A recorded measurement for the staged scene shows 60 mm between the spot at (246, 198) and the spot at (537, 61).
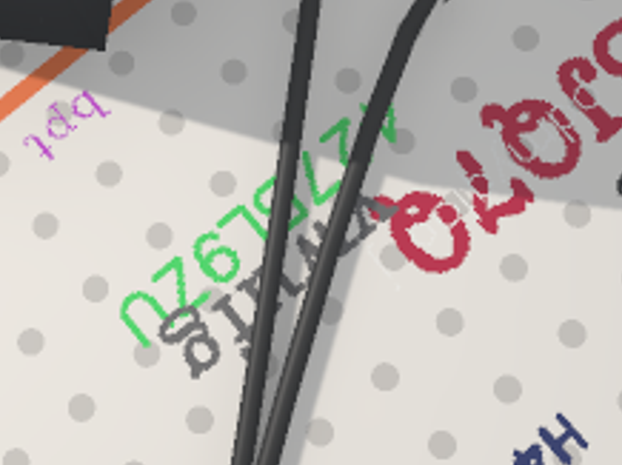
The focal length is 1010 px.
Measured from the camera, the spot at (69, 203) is 186 mm away.
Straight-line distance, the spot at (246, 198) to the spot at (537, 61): 60 mm.
